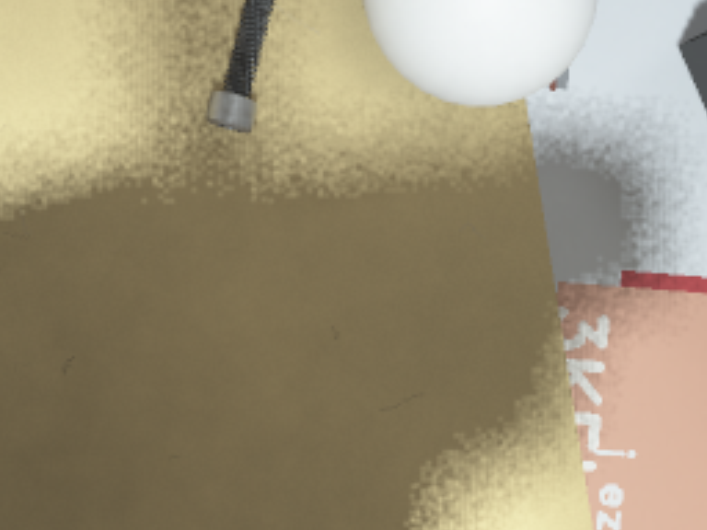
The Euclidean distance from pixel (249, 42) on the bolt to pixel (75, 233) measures 5 centimetres.
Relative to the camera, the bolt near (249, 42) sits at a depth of 33 centimetres.
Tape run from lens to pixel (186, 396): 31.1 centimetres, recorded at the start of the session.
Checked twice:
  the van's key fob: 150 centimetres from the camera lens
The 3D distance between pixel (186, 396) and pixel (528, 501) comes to 6.8 centimetres.
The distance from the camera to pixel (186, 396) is 31.1 centimetres.
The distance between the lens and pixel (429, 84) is 29.1 centimetres.
